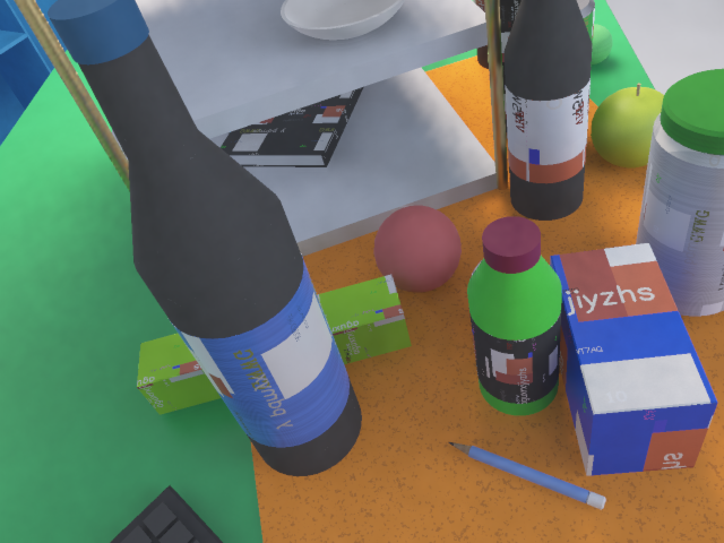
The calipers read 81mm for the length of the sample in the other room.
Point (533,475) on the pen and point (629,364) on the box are 90mm apart.
